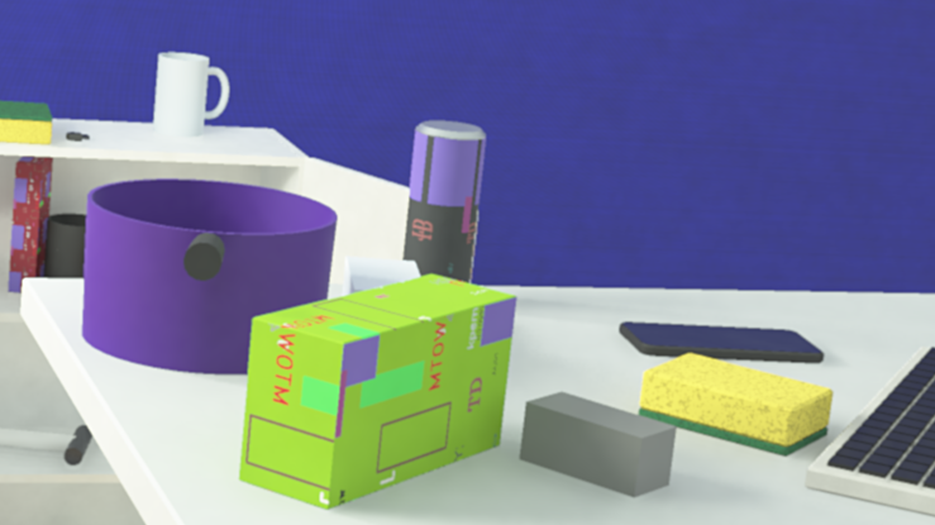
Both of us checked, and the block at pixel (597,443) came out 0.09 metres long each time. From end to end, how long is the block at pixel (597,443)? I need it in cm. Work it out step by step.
Physical size ≈ 9.0 cm (your figure)
So the length is 9.0 cm.
